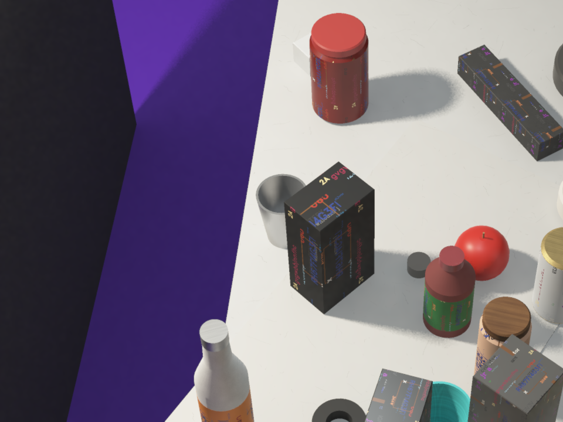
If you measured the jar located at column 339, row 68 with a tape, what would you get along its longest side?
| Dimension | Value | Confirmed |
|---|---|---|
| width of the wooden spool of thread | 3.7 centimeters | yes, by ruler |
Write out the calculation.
Depth ≈ 191.9 cm
Edge pixels: (338, 13), (338, 123)
Size in pixels = 123 - 13 = 110 px
Focal length ≈ 1400 px
Real size = depth * size in pixels / focal length = 191.9 * 110 / 1400 = 15.1 cm
